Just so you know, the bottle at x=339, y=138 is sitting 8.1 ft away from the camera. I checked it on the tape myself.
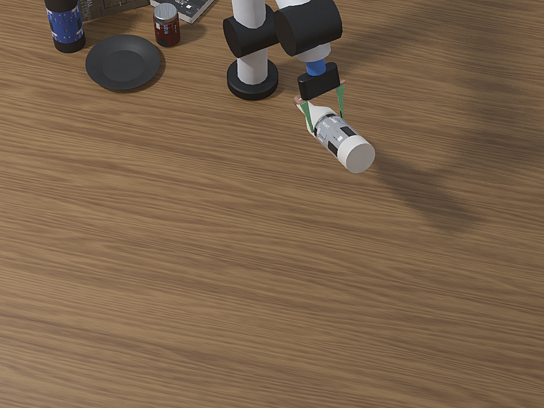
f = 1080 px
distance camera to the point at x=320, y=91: 8.1 ft
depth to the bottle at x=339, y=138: 8.1 ft
